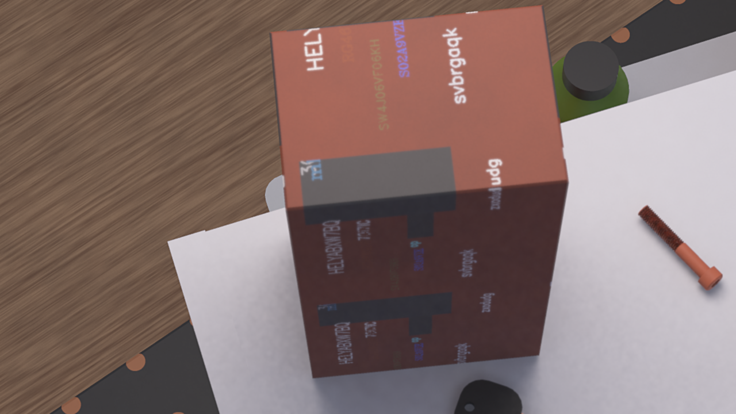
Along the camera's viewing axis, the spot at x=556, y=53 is 2053 mm out.
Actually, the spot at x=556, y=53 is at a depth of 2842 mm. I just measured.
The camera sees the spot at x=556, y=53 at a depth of 2842 mm.
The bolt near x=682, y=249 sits 1193 mm from the camera.
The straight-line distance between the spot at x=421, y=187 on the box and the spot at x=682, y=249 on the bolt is 293 mm.
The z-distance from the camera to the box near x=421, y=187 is 946 mm.
